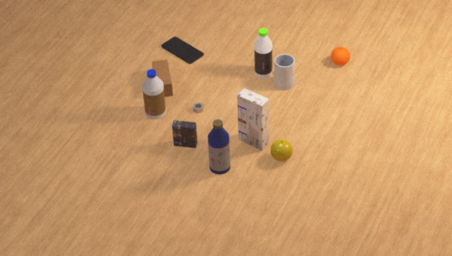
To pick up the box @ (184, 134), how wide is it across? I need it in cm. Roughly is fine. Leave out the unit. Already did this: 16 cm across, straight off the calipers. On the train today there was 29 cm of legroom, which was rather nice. 16
